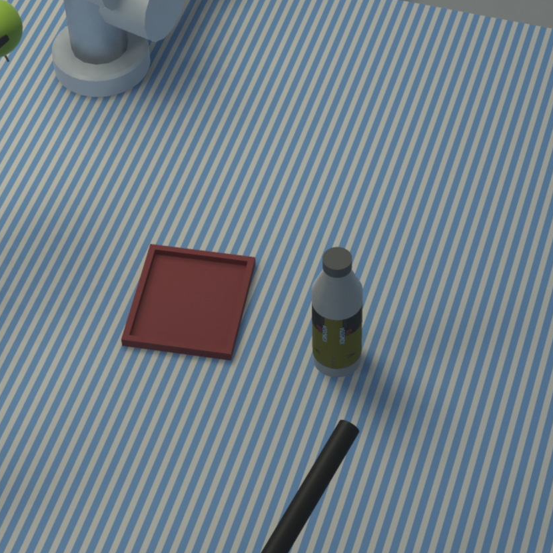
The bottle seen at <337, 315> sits 175 cm from the camera.
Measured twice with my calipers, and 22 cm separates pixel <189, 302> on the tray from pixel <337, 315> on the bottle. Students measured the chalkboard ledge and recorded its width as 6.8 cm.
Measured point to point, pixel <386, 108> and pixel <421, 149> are 8 cm apart.
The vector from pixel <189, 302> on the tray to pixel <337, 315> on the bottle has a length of 22 cm.
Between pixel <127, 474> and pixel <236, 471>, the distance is 11 cm.
